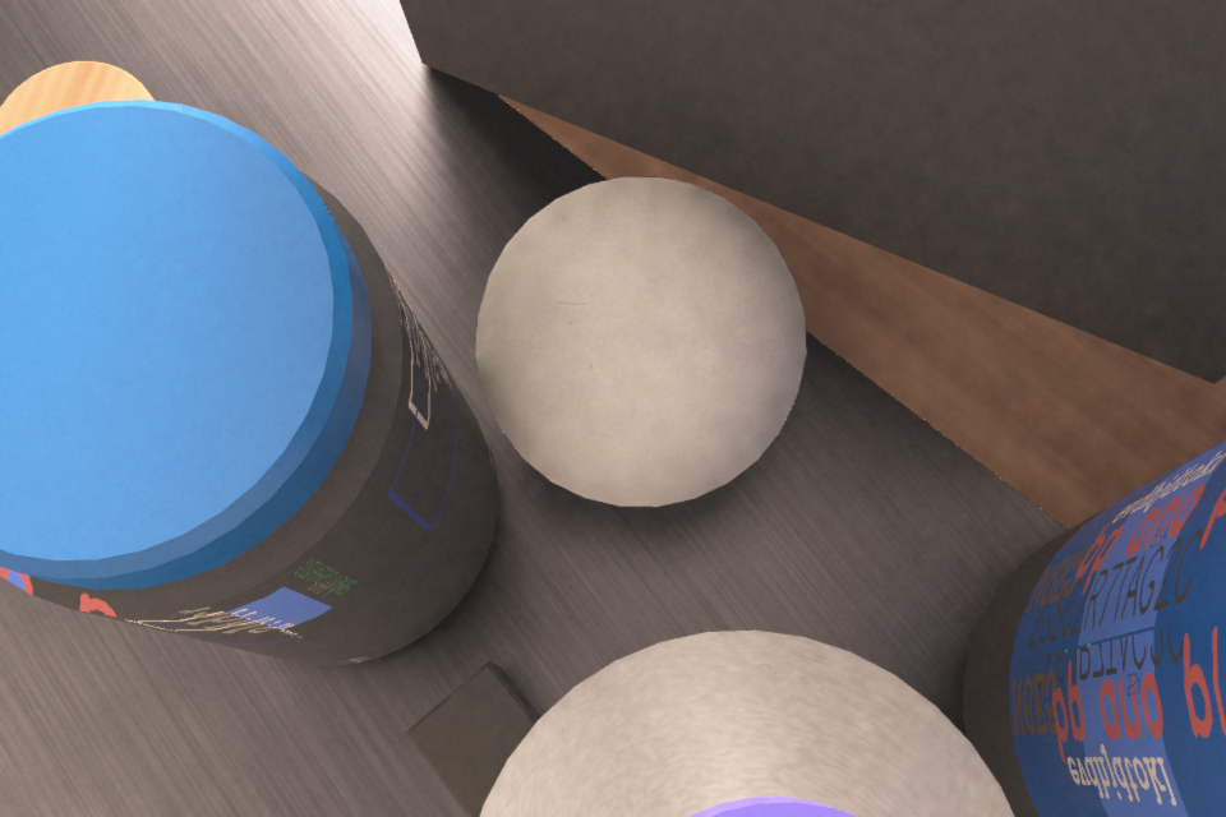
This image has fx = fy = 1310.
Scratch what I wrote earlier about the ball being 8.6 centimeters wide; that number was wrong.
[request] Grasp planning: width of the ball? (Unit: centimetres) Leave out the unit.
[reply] 6.3
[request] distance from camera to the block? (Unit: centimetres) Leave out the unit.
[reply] 25.9
